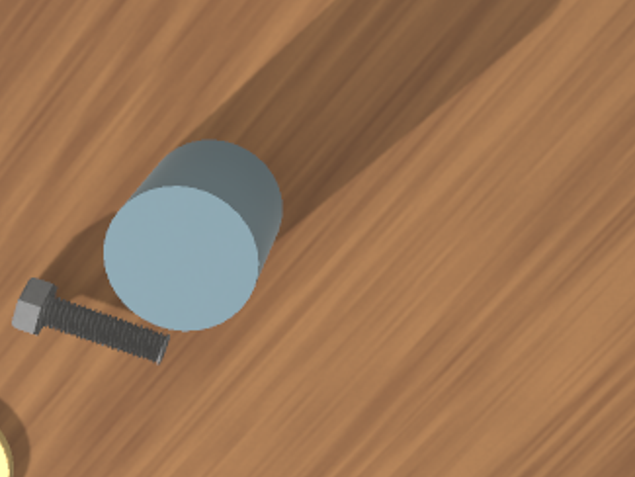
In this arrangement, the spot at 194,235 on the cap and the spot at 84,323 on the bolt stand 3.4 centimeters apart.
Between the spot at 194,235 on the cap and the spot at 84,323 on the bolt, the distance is 3.4 centimeters.
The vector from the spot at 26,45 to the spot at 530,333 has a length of 8.5 centimeters.
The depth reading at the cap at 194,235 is 15.7 centimeters.
